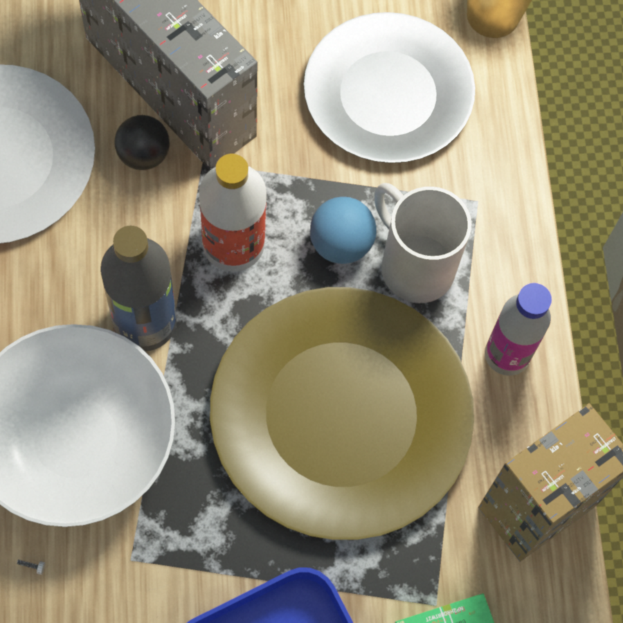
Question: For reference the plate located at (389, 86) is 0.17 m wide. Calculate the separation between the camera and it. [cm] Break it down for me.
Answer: Physical span ≈ 17.0 cm (given)
Edge pixels: (304, 87), (474, 87)
Span in pixels = 474 − 304 = 170 px
Focal length ≈ 1470 px
Depth = focal length × physical span ÷ span in pixels = 1470 × 17.0 ÷ 170 = 147.0 cm
